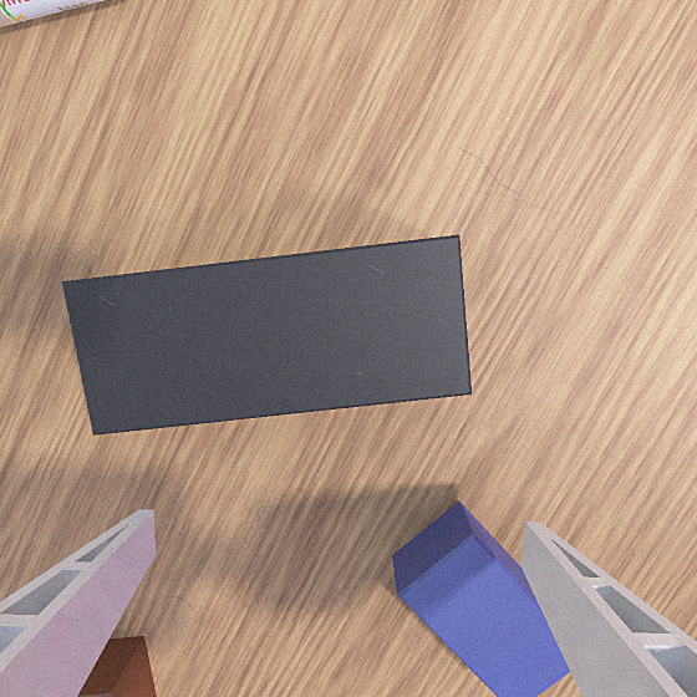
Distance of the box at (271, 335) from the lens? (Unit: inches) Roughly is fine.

5 inches

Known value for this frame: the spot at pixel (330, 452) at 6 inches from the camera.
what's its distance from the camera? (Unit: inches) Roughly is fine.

6 inches

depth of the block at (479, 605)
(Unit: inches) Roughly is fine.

5 inches

